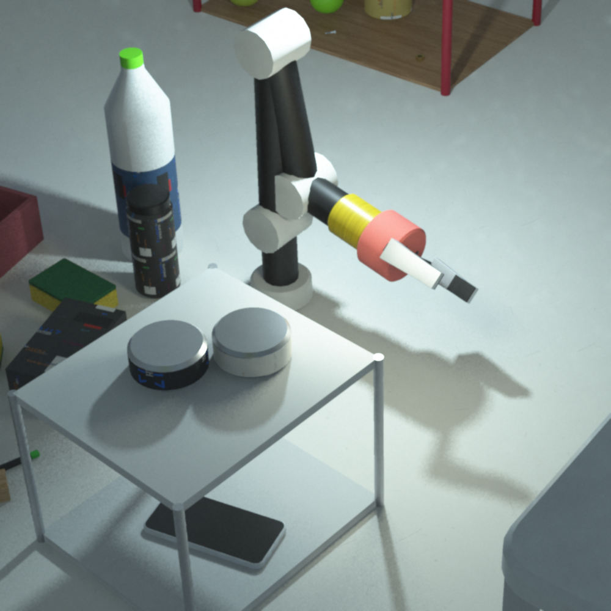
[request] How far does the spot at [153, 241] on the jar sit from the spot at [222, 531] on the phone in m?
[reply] 0.472 m
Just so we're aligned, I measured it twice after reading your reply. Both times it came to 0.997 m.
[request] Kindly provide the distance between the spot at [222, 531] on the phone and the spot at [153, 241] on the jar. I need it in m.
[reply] 0.997 m
